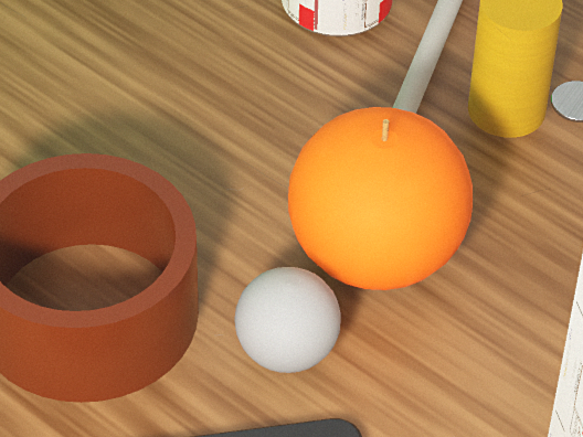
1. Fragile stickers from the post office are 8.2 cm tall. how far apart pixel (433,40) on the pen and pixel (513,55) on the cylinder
Somewhere around 7.2 cm.
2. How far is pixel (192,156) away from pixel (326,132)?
Approximately 9.7 cm.
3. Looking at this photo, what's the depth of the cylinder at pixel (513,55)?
It's roughly 89.8 cm from the lens.
